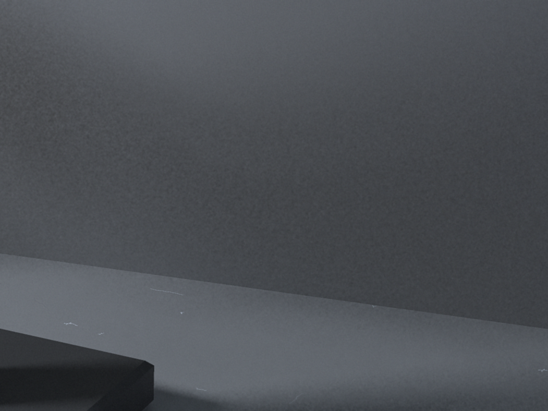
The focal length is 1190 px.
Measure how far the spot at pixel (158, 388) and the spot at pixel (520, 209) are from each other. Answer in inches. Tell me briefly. 5.4 inches
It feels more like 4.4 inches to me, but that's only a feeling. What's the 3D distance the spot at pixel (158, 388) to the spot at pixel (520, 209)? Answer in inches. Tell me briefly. Estimated: 5.4 inches.
